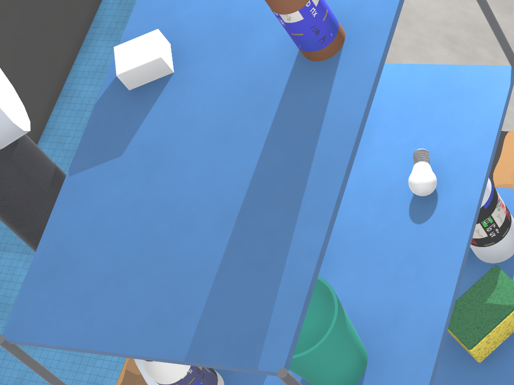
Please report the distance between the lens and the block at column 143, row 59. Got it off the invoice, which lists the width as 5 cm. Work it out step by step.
True span: about 5.0 cm (from the question)
Edge pixels: (115, 70), (170, 48)
Span in the image = sqrt((170 - 115)^2 + (70 - 48)^2) = 59 px
Focal length: about 1580 px
Depth = focal length * true span / span in the image = 1580 * 5.0 / 59 = 133.9 cm
